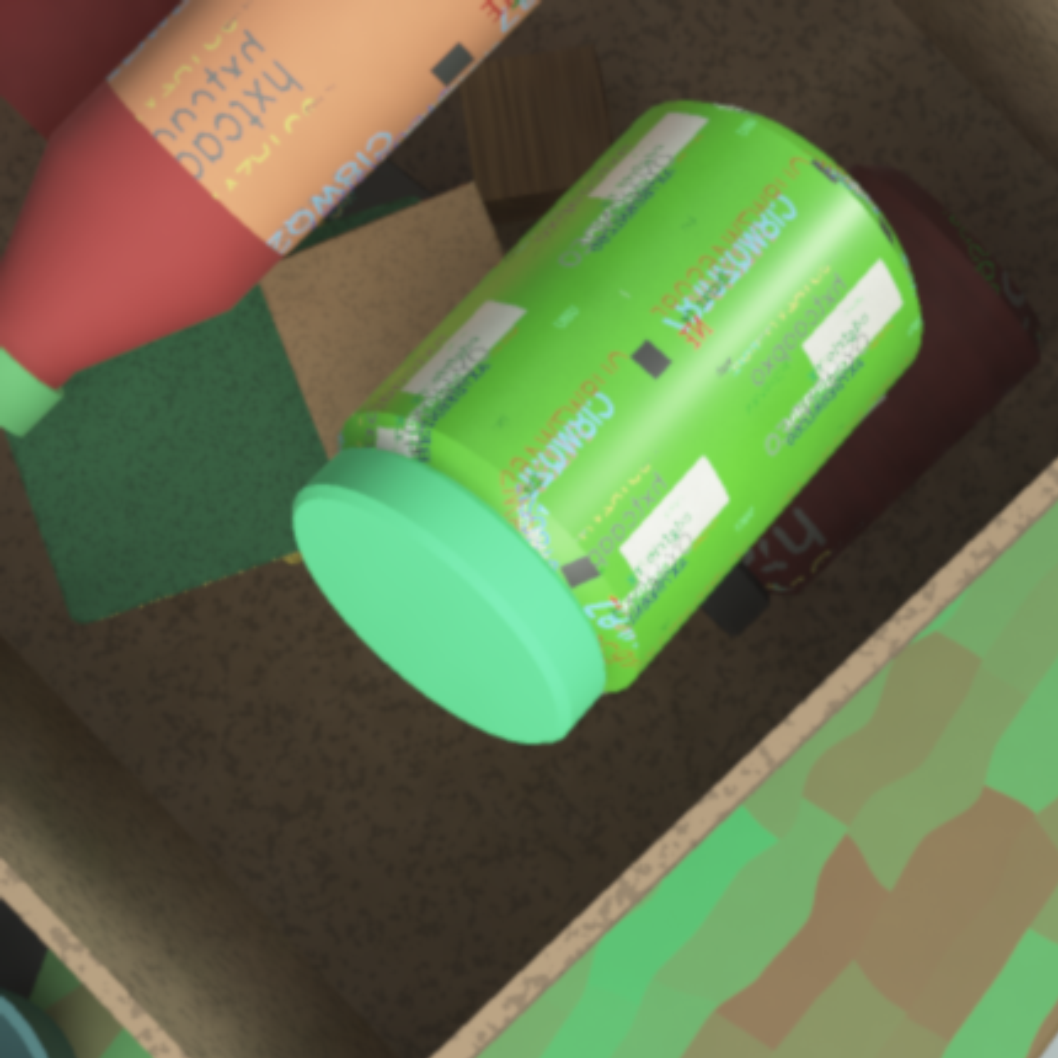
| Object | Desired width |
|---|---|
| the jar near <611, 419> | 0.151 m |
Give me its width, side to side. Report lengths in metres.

0.077

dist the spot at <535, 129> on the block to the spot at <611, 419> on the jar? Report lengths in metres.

0.219

